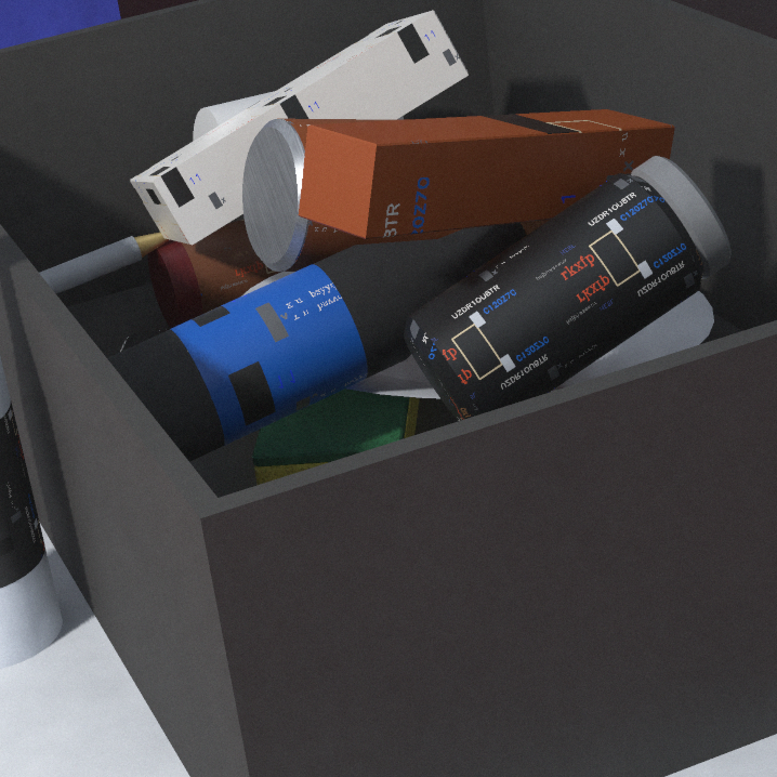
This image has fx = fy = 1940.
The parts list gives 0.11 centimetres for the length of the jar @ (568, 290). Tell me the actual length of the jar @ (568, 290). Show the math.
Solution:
0.11 centimetres can't be right, so I'll go by the picture.
Distance from the camera ≈ 86.4 cm
Opposite edges: (431, 385), (706, 199)
Apparent span = √((706 - 431)² + (385 - 199)²) = 332 px
True span = distance from the camera · apparent span / focal length = 86.4 · 332 / 1940 = 14.8 cm
